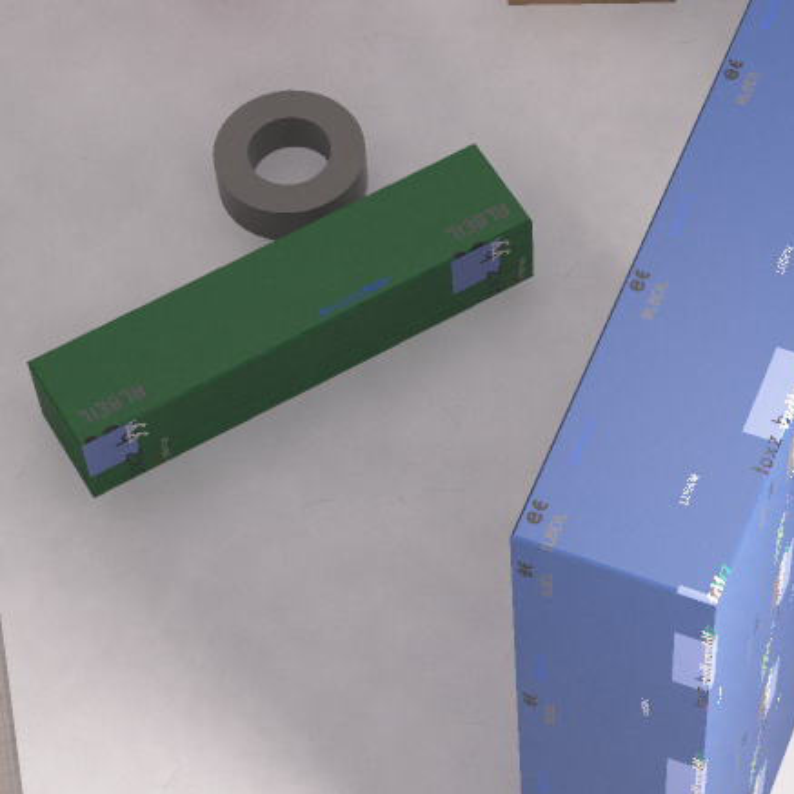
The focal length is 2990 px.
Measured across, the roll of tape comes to 6 cm.
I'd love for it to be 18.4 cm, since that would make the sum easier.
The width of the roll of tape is 6 cm.
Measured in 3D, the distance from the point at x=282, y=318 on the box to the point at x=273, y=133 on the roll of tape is 10.7 cm.
